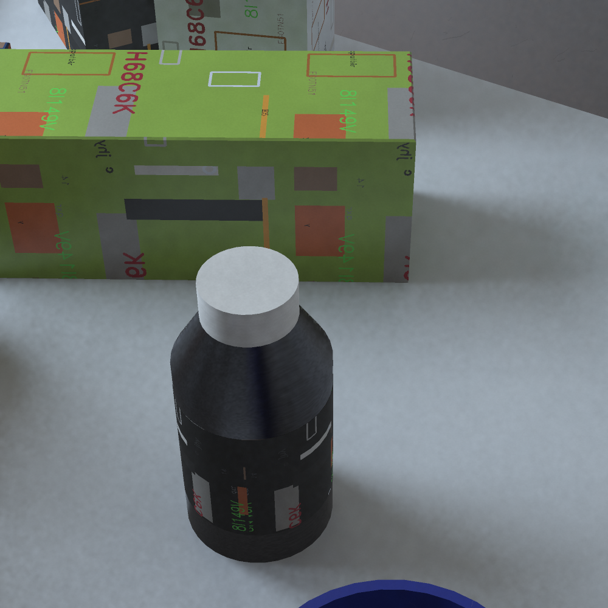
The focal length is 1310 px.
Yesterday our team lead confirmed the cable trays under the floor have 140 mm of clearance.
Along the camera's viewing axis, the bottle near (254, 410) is 384 mm out.
